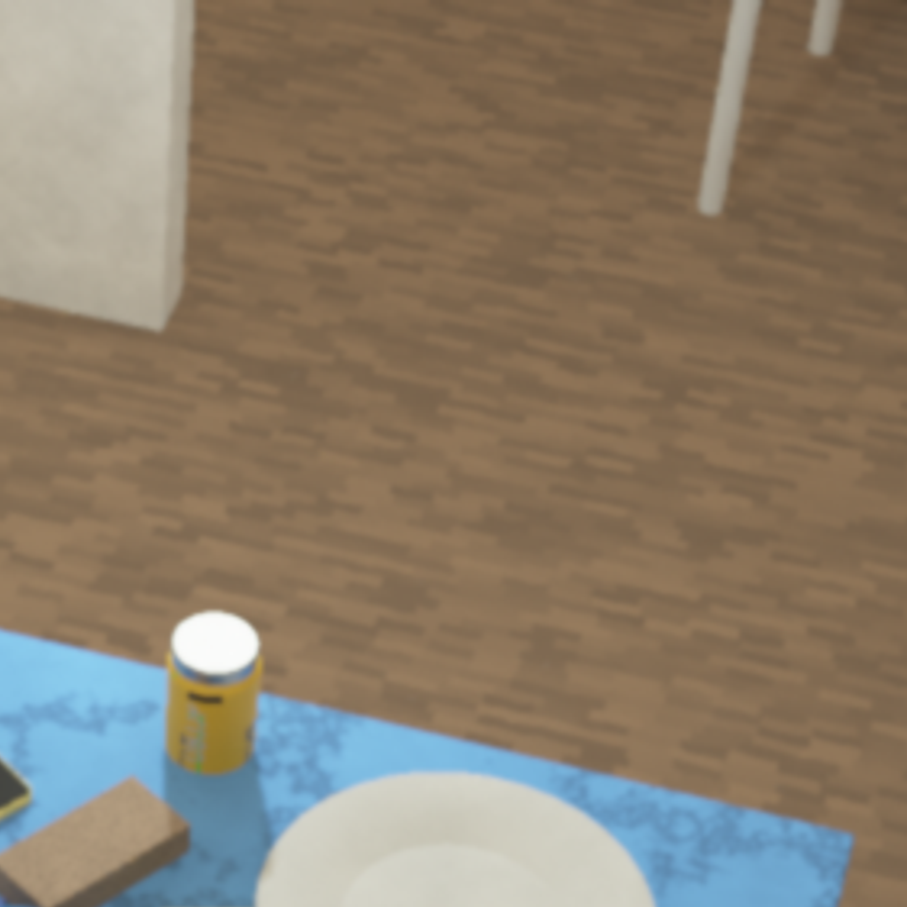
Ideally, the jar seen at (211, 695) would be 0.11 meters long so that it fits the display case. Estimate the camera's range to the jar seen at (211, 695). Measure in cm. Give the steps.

True size ≈ 10.9 cm
Opposite edges: (213, 618), (213, 773)
Size in pixels = 773 - 618 = 155 px
Focal length ≈ 3350 px
Distance = focal length * true size / size in pixels = 3350 * 10.9 / 155 = 235.6 cm
